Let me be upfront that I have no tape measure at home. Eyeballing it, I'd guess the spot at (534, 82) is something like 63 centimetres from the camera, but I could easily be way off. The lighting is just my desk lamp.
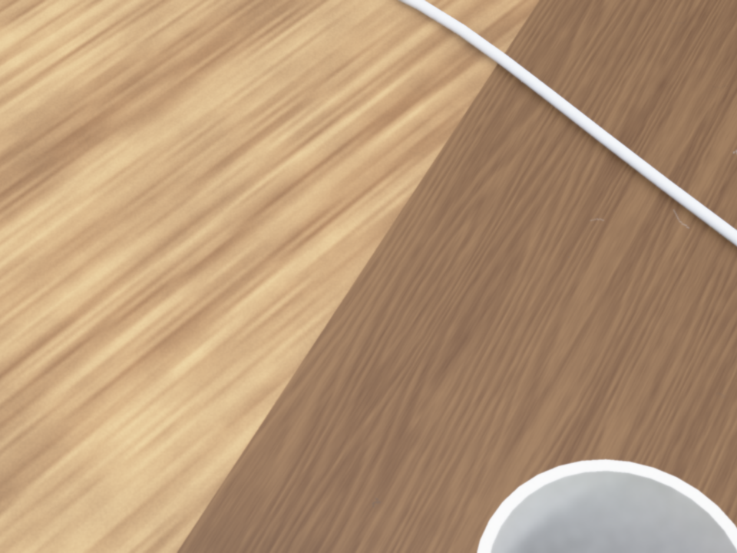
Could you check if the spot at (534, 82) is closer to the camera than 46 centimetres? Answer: No.
